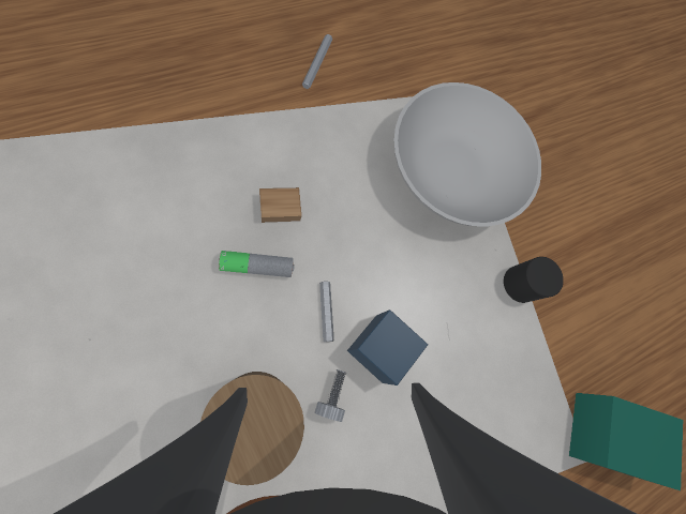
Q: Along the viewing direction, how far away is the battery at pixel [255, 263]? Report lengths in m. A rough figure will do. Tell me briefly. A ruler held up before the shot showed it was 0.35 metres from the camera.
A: The camera sees the battery at pixel [255, 263] at a depth of 0.35 metres.
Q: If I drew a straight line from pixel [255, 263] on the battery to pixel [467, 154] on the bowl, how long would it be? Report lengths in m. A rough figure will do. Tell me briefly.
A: The distance from pixel [255, 263] on the battery to pixel [467, 154] on the bowl is 0.26 metres.
